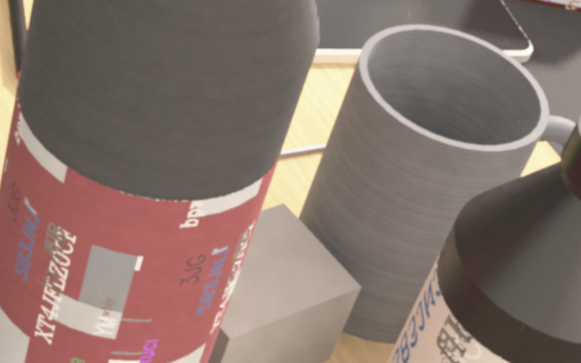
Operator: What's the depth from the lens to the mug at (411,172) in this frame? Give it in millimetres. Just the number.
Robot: 509
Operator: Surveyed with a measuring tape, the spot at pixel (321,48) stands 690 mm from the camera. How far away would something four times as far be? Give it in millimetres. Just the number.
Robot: 2760
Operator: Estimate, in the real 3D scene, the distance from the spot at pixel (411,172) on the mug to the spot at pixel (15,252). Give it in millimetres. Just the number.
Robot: 166
